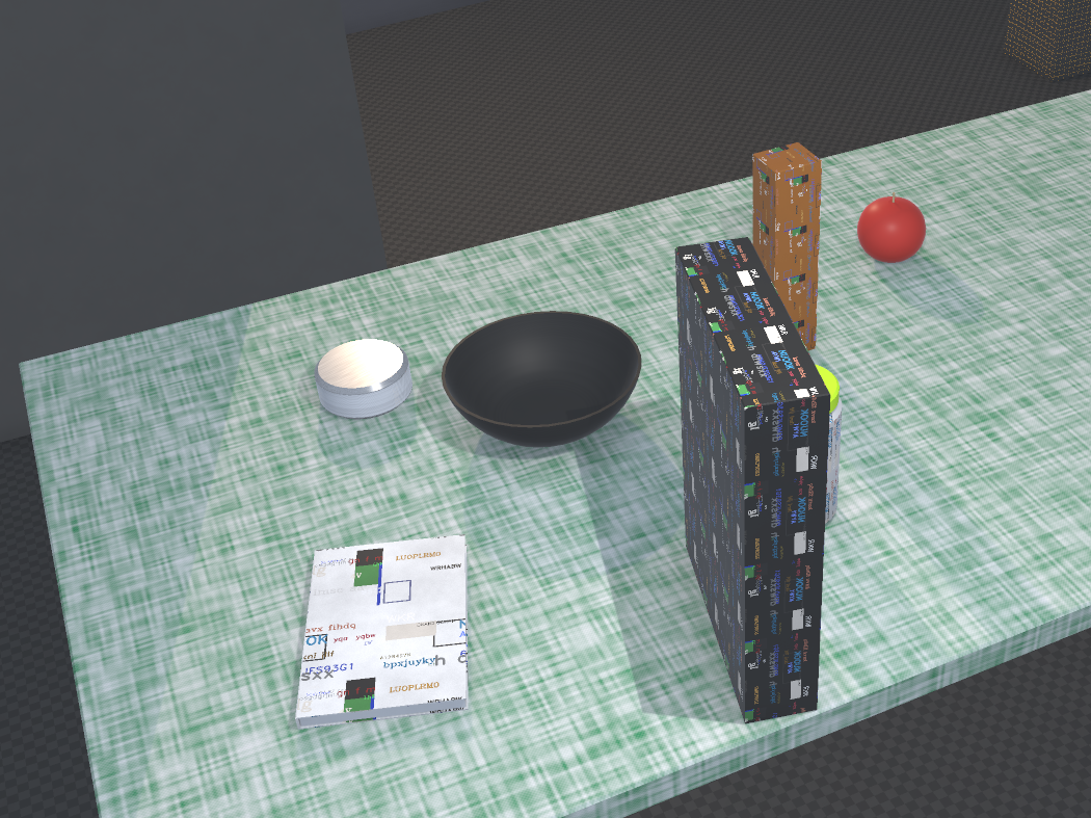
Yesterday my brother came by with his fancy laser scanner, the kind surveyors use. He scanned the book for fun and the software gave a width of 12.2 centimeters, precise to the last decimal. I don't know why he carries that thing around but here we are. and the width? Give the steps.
True span ≈ 12.2 cm, as given
There's nothing to calculate: the width is 12.2 cm.
